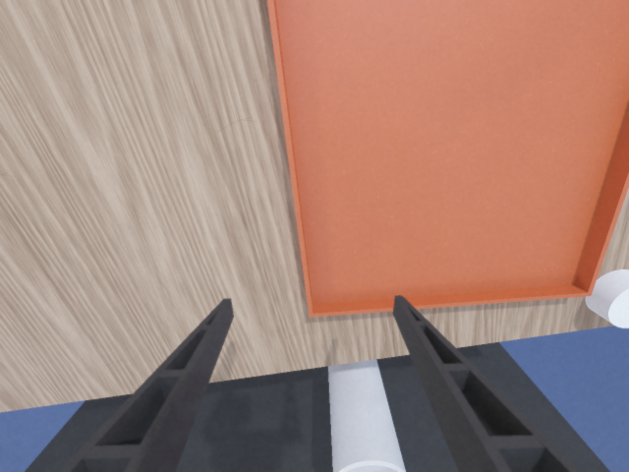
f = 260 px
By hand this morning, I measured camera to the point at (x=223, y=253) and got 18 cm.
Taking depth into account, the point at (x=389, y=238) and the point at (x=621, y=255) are 16 cm apart.
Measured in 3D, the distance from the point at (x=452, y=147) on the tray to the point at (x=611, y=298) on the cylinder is 15.2 cm.
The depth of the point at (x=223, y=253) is 18 cm.
